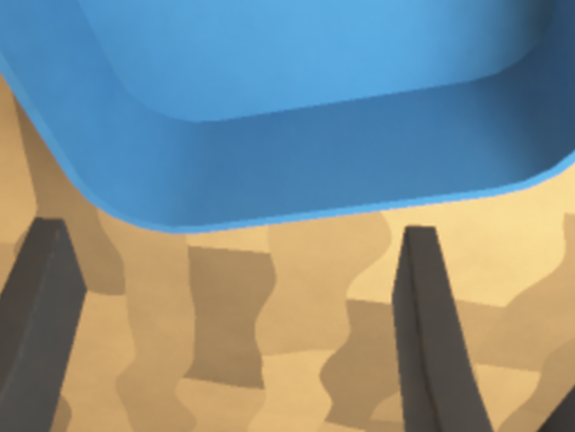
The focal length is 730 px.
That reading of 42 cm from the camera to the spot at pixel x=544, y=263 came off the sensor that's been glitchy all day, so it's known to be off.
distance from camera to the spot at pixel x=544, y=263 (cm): 36.4
